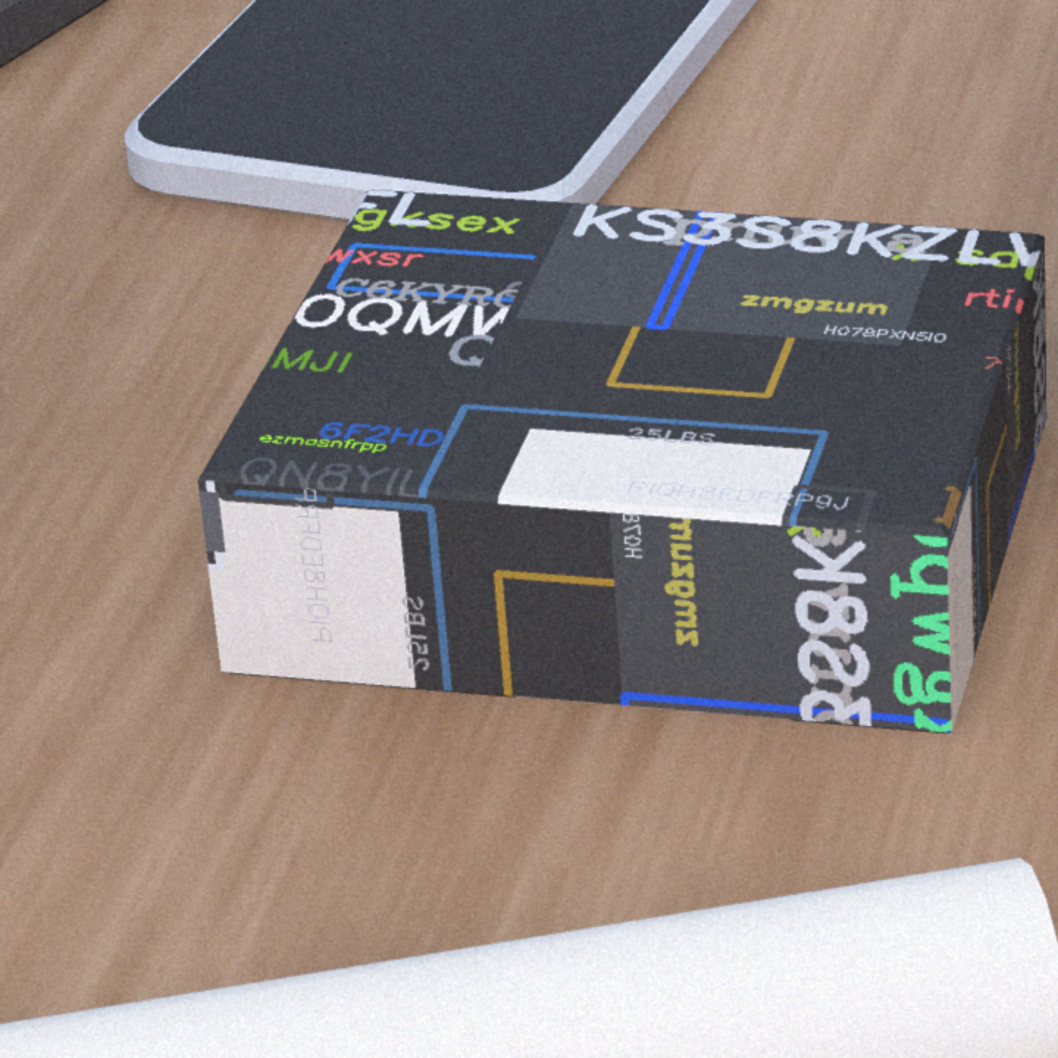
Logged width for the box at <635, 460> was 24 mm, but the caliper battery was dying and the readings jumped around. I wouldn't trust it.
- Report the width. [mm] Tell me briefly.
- My estimate is 99 mm.
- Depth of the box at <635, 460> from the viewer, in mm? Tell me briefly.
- The depth is 550 mm.
